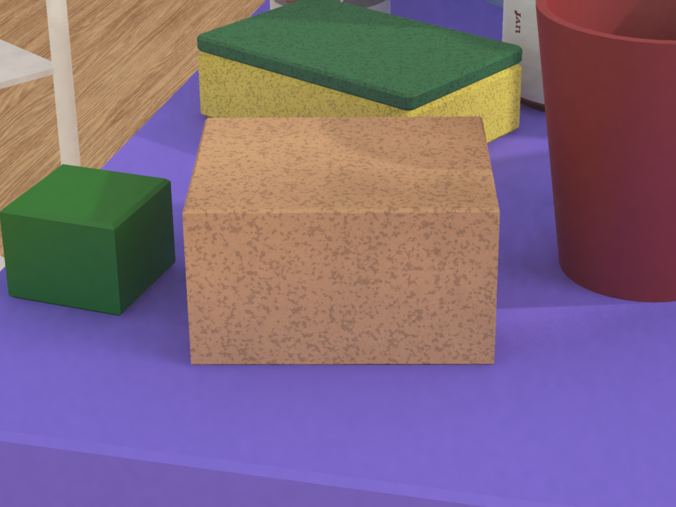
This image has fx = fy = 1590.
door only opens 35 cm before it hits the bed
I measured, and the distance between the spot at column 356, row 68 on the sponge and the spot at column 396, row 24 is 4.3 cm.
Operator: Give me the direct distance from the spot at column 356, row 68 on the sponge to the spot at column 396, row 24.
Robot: 4.3 cm.
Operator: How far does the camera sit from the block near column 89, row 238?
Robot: 37.8 cm.
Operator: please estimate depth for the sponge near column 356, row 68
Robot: 46.5 cm.
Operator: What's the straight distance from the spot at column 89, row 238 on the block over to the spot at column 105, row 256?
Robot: 0.6 cm.
